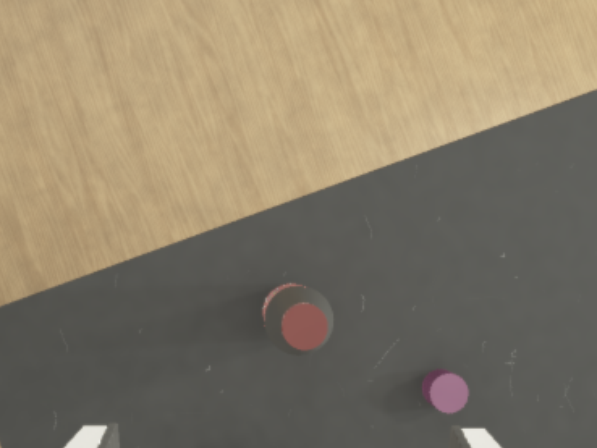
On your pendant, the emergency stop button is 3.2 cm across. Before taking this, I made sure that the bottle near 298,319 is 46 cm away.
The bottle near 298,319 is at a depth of 46 cm.
